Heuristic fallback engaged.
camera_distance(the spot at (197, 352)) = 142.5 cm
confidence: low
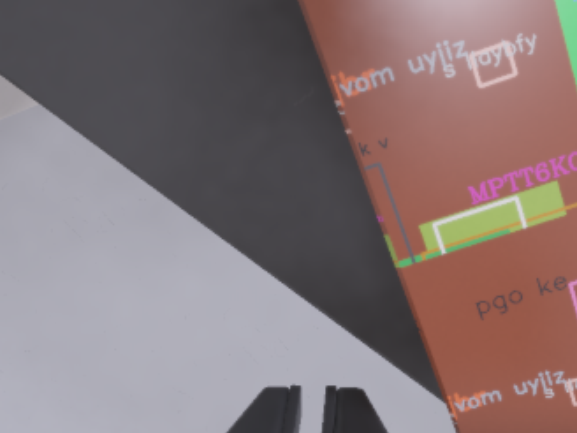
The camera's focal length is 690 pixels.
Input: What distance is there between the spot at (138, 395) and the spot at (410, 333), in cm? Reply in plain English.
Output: Roughly 120.4 cm.
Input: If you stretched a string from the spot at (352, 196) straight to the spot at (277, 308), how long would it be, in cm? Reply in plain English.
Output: 106.2 cm or so.
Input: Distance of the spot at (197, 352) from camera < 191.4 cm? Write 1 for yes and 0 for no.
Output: 1
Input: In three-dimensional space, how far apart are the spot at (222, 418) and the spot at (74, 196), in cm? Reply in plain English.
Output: Looks like 49.4 cm.
